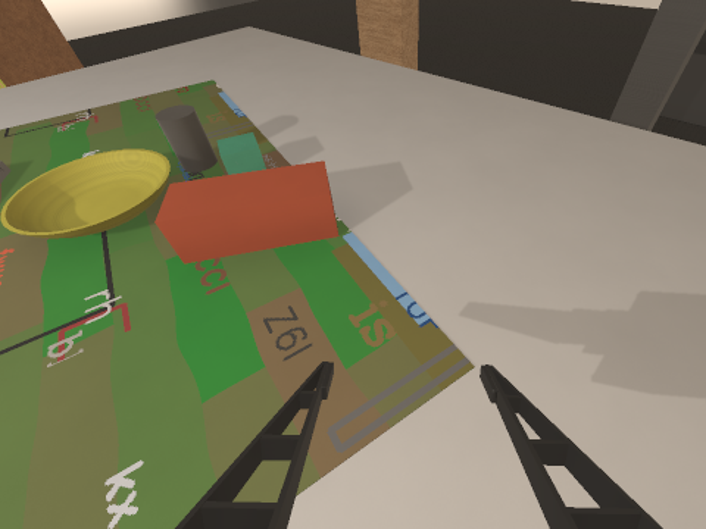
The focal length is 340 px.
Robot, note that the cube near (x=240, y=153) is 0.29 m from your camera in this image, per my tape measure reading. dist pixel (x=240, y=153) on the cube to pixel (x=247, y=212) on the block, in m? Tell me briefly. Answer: 0.09 m
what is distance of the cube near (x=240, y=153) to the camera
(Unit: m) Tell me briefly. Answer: You said it's 0.29 m.
